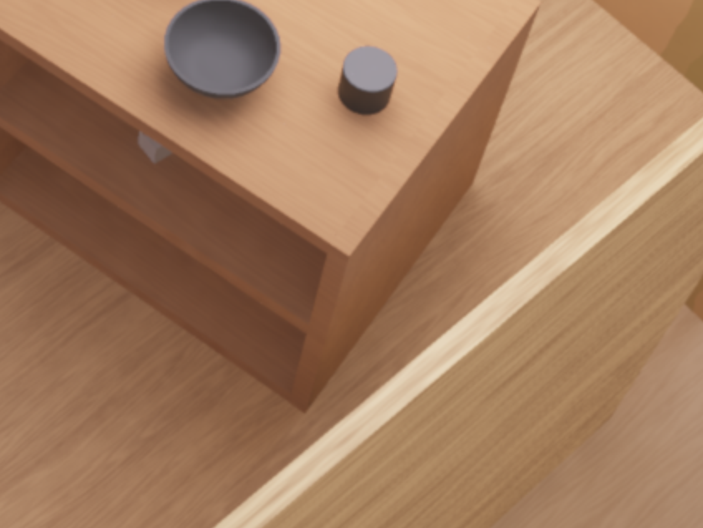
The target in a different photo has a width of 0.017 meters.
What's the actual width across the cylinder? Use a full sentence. The cylinder measures 0.04 meters across.
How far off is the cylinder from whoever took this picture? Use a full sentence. The cylinder sits 1.29 meters from the camera.
